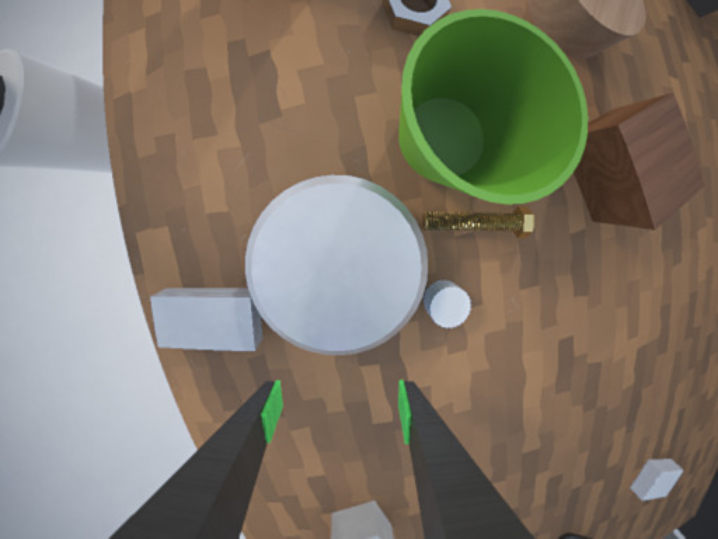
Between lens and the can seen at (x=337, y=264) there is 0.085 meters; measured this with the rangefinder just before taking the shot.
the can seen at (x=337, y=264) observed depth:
0.085 meters.
